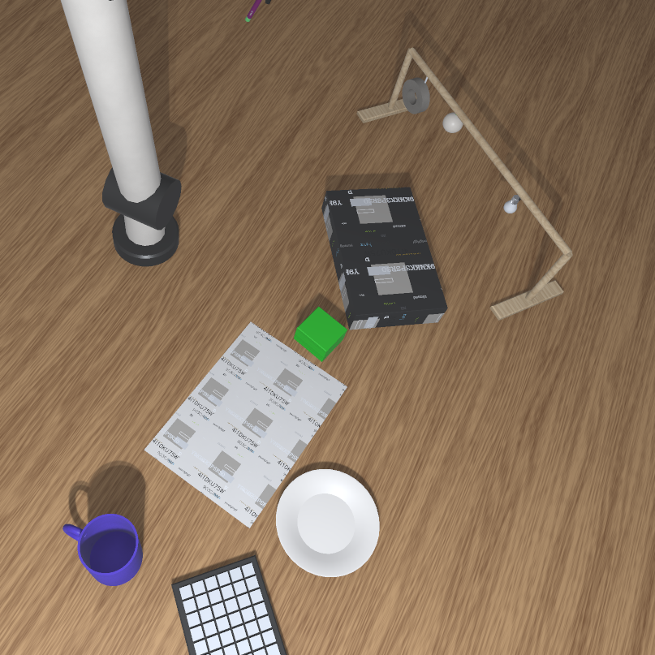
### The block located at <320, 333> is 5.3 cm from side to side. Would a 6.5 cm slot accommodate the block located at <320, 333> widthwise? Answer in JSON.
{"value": true}

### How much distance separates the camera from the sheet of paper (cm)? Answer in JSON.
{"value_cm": 84.8}

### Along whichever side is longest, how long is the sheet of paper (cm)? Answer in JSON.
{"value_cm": 22.3}

